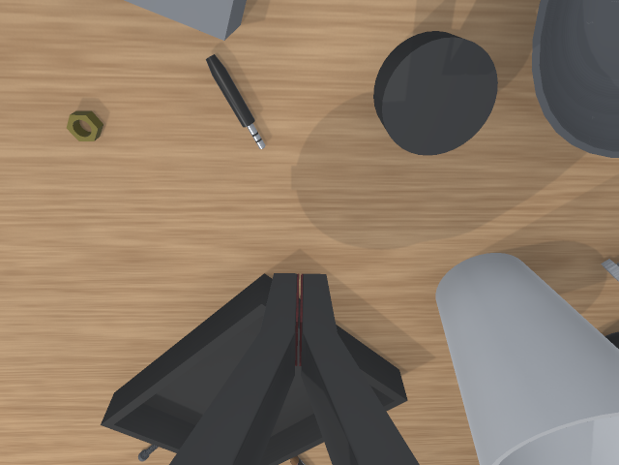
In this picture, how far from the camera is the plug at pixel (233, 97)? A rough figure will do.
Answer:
17 cm.
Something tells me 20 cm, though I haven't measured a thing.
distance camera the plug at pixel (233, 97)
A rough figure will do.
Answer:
17 cm.
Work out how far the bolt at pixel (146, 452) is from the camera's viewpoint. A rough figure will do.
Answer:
36 cm.
